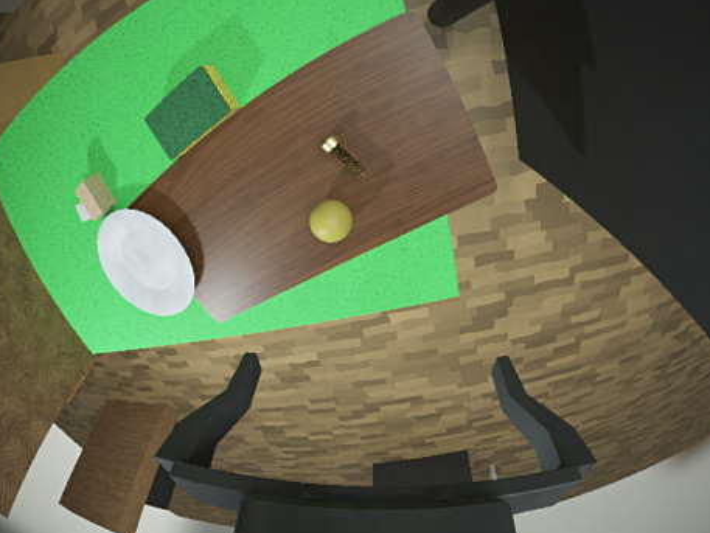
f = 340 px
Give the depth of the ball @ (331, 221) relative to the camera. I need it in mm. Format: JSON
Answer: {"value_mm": 424}
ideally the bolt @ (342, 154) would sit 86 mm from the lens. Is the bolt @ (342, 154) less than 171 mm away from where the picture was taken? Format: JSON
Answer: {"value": false}
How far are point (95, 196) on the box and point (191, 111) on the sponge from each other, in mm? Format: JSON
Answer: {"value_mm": 241}
